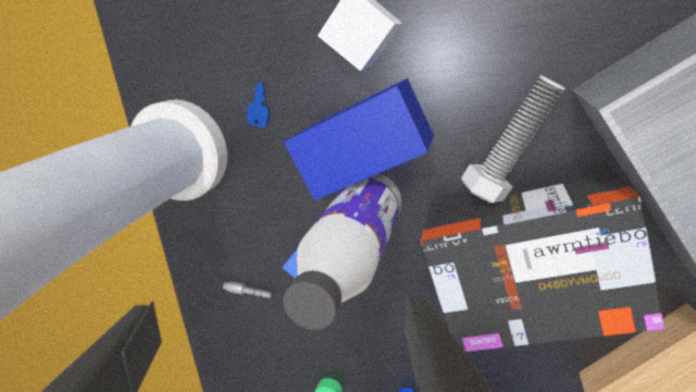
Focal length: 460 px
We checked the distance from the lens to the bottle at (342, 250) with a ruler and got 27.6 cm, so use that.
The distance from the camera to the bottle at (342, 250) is 27.6 cm.
